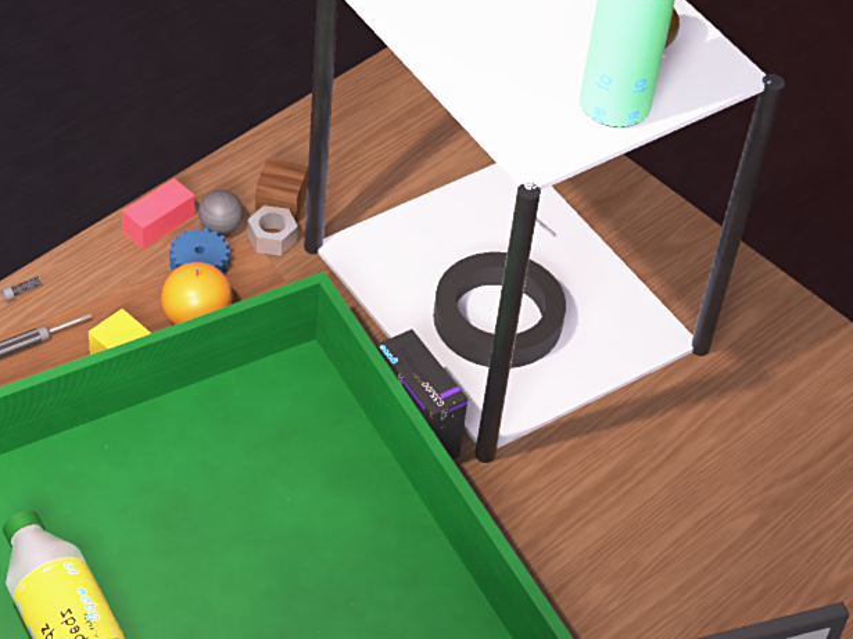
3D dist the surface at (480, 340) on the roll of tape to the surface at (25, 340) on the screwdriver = 0.38 metres
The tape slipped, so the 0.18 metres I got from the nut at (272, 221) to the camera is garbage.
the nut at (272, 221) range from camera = 1.91 metres
